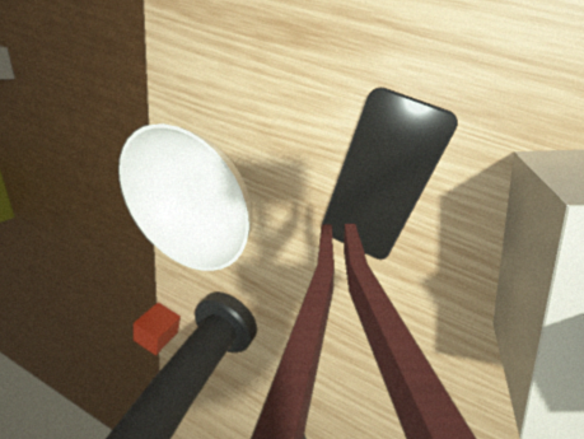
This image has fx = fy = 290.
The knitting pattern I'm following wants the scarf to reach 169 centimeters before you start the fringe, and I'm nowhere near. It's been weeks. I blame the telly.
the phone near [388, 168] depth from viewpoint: 23 centimeters
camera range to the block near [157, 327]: 46 centimeters
